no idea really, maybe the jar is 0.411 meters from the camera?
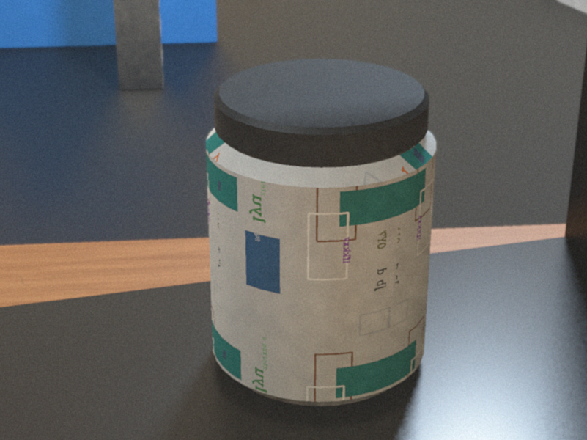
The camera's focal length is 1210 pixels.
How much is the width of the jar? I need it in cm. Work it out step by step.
Depth ≈ 45.5 cm
Edge pixels: (209, 232), (430, 232)
Size in the image = 430 - 209 = 221 px
Physical size = depth * size in the image / focal length = 45.5 * 221 / 1210 = 8.3 cm
